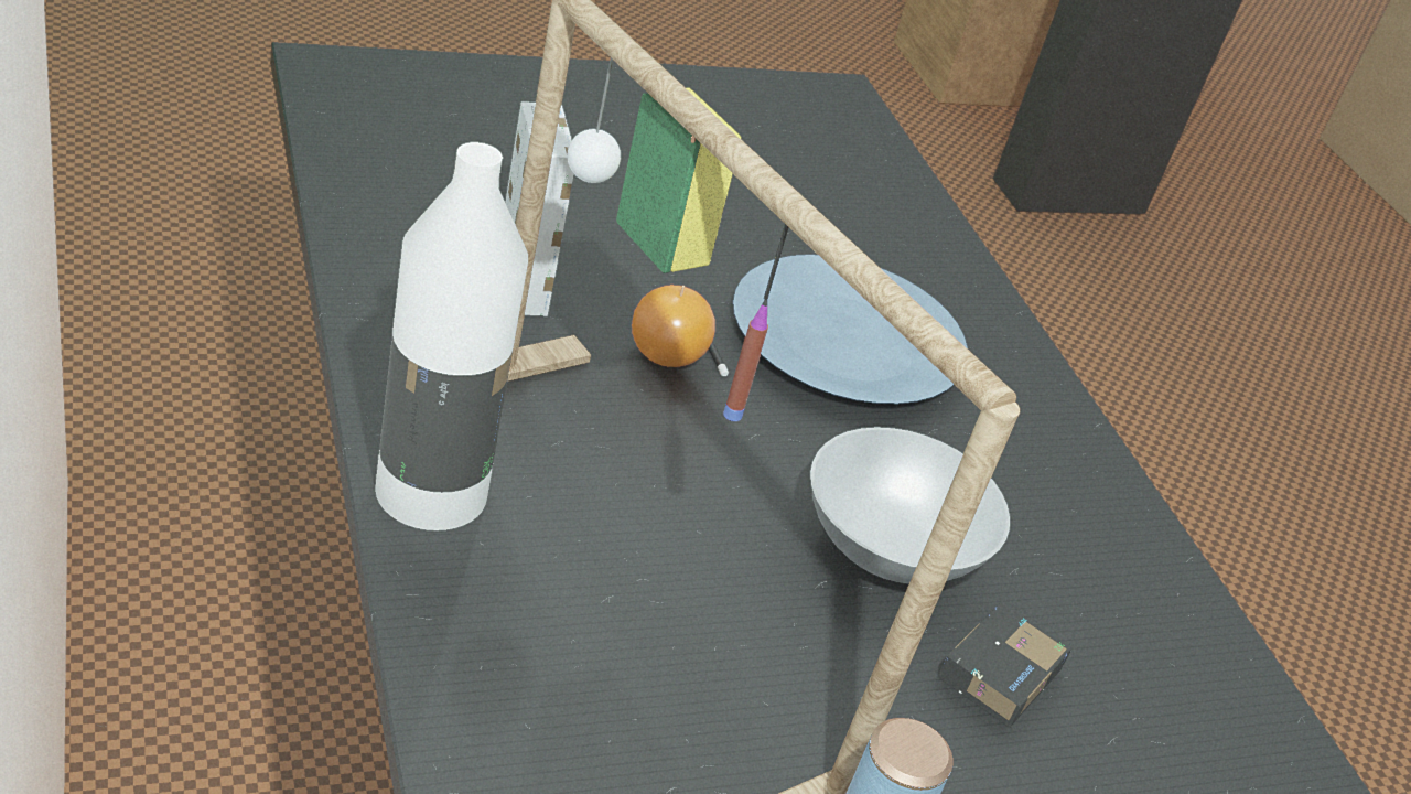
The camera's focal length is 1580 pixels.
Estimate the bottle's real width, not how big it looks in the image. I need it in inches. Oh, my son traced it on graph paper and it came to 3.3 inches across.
3.3 inches

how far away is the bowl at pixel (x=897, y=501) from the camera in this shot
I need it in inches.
52.1 inches

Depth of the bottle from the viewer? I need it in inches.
42.8 inches

